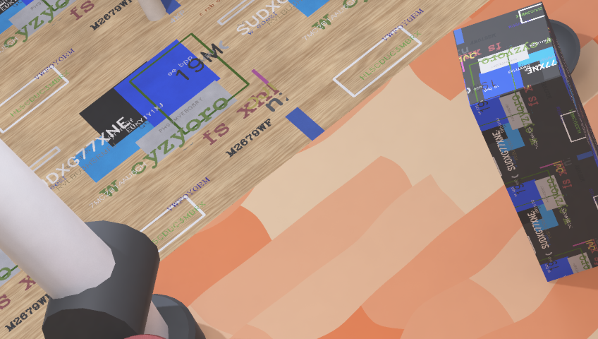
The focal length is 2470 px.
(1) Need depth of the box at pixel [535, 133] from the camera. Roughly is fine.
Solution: 1.7 m.
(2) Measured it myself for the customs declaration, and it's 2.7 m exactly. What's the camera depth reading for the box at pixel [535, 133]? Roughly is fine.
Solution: 2.7 m.
